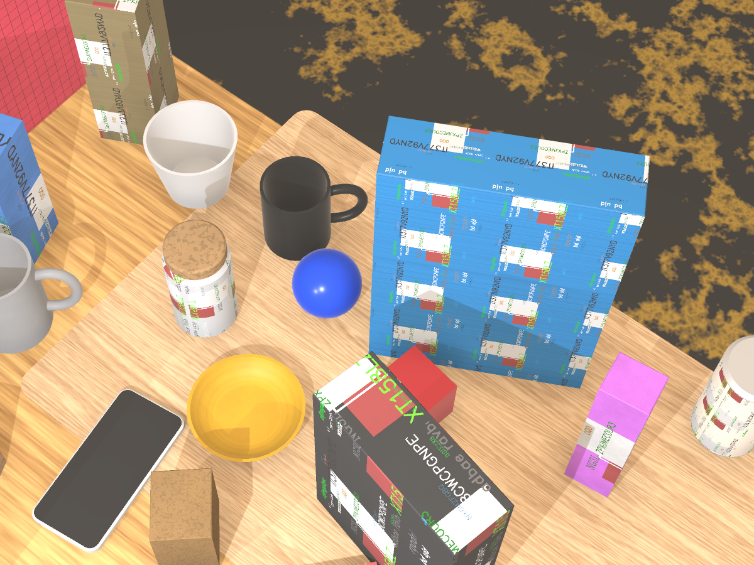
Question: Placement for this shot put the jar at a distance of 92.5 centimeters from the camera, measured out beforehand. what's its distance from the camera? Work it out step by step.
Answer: Distance from the camera = 92.5 cm (from the question)
No estimate is needed, so the answer is 92.5 cm.
